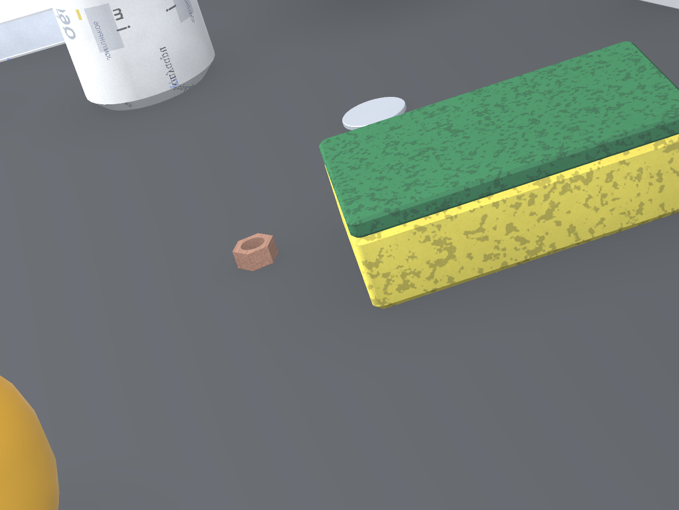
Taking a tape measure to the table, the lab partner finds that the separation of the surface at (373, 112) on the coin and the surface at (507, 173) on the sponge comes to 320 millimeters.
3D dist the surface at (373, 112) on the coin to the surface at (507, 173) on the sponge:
320 millimeters
